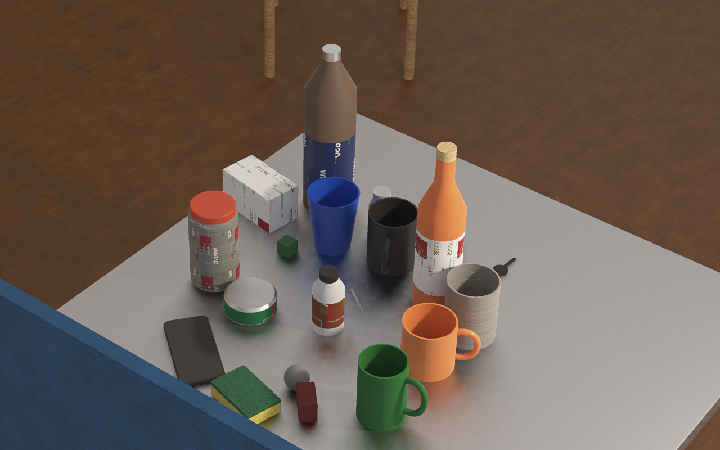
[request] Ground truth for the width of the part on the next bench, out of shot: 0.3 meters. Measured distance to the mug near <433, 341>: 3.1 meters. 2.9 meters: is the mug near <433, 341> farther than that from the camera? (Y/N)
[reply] Y.
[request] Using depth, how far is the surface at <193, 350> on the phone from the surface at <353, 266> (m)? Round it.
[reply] It comes to 0.4 meters.
